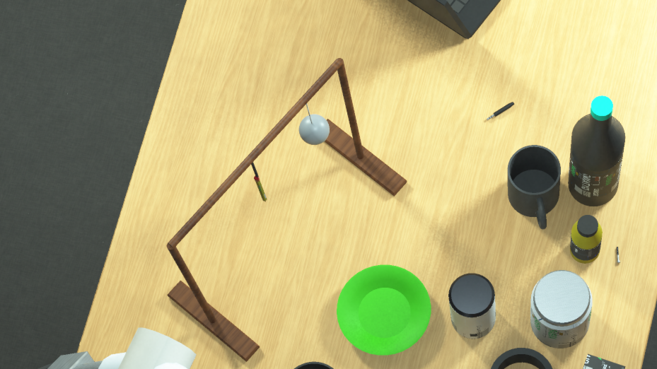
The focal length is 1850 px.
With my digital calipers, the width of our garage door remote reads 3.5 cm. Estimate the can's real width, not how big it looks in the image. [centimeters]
About 6 cm

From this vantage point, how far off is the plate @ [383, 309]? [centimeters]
About 275 cm

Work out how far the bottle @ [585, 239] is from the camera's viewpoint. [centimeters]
About 267 cm

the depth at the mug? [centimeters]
About 279 cm

